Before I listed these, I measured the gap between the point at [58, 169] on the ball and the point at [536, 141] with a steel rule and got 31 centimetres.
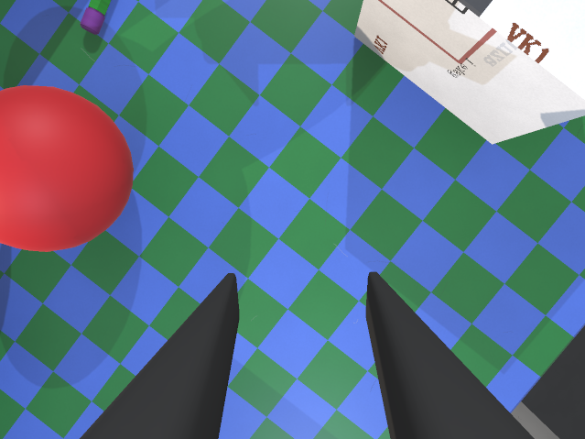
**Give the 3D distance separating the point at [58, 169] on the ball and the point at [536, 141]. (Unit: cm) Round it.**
31 centimetres

